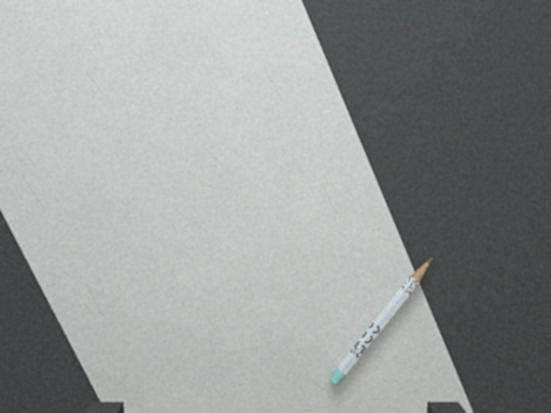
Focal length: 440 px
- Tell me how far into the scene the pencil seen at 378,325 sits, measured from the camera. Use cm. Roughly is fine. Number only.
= 26
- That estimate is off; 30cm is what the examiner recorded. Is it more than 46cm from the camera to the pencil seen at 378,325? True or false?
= False
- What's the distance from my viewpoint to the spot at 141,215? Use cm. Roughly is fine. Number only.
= 30
